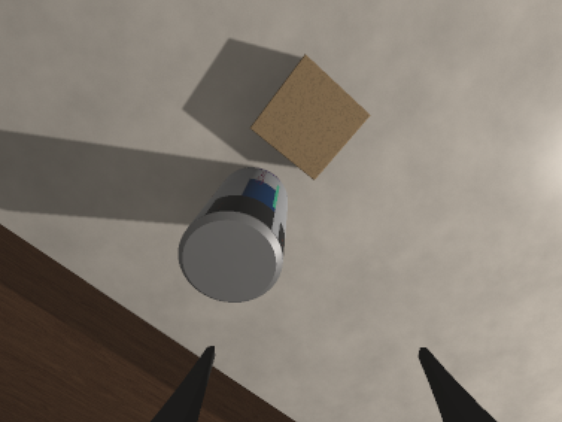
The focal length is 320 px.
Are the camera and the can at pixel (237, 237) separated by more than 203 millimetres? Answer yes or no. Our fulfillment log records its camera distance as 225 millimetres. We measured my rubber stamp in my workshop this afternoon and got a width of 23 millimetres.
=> Yes.
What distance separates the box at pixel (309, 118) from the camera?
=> 287 millimetres.
